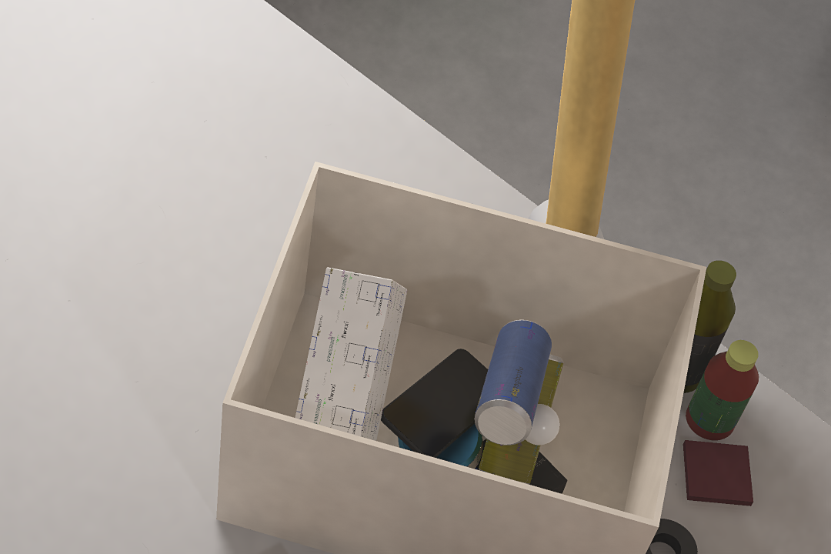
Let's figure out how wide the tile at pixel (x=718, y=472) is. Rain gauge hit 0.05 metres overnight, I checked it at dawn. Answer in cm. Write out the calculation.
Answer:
Depth ≈ 175.9 cm
Edge pixels: (685, 469), (750, 476)
Span in pixels = √((750 − 685)² + (476 − 469)²) = 65 px
Focal length ≈ 1690 px
Physical span = depth × span in pixels / focal length = 175.9 × 65 / 1690 = 6.8 cm
